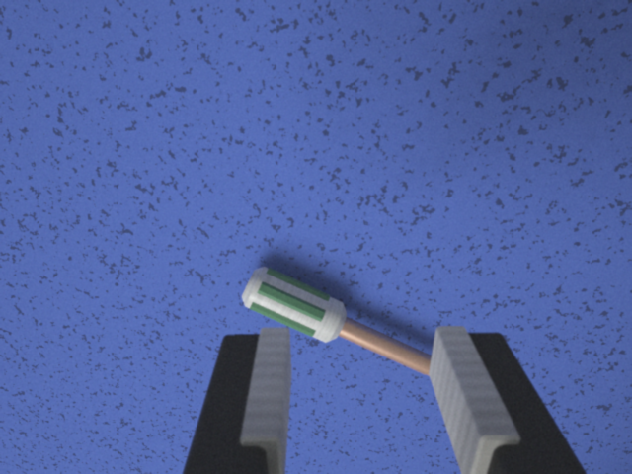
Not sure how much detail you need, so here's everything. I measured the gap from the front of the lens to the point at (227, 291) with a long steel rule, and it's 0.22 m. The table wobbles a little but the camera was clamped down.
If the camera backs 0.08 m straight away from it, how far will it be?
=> 0.3 m
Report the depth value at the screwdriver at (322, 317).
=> 0.194 m
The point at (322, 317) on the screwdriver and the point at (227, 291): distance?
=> 0.058 m
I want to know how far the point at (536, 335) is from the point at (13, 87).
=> 0.284 m
